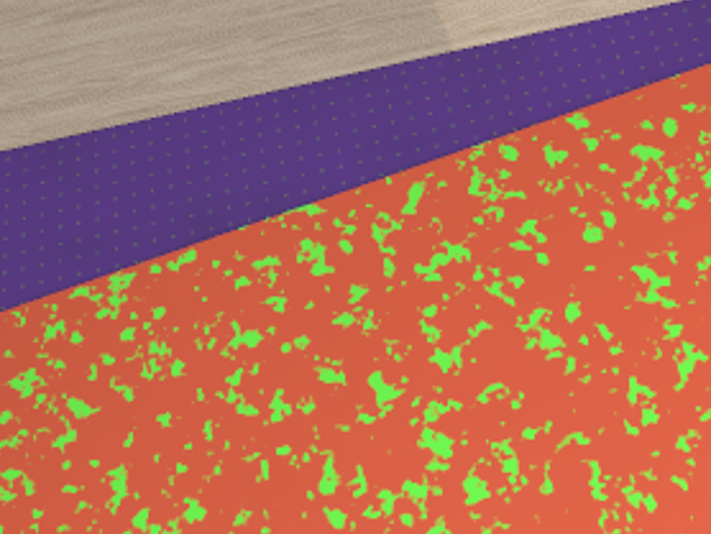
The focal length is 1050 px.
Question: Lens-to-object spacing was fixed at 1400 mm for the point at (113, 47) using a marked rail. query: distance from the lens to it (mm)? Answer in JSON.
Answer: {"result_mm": 1400}

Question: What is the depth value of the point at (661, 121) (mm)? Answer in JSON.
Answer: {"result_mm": 337}

